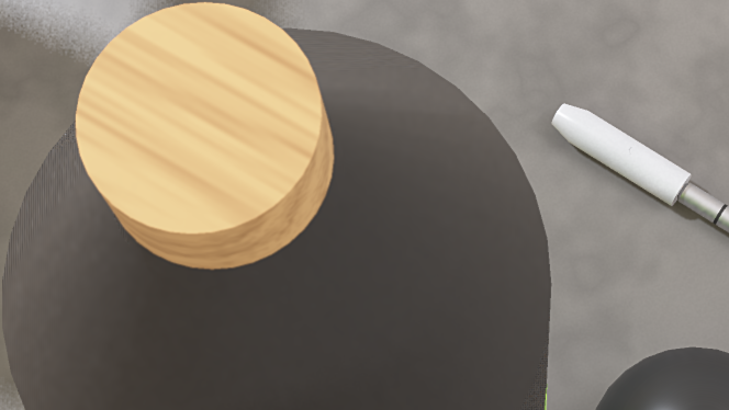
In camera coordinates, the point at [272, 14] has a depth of 58 centimeters.
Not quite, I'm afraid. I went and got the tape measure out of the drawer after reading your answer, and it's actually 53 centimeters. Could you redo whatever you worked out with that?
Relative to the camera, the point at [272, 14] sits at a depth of 53 centimeters.
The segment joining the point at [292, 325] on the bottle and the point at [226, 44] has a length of 4 centimeters.
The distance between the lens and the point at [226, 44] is 22 centimeters.
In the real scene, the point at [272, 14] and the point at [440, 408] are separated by 28 centimeters, point to point.
